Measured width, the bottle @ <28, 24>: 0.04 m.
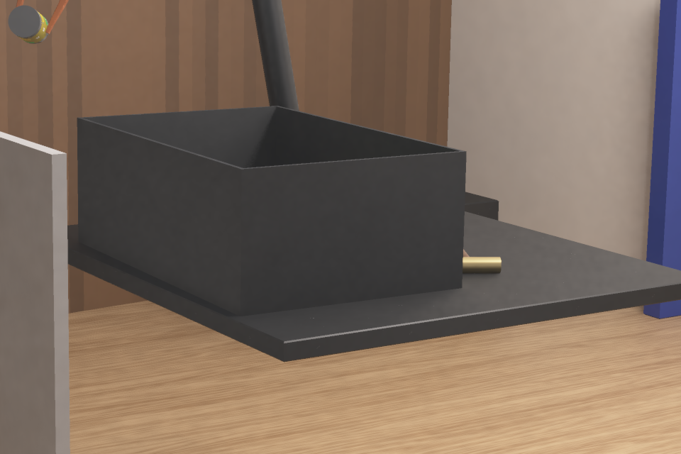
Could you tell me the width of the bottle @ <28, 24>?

0.04 m

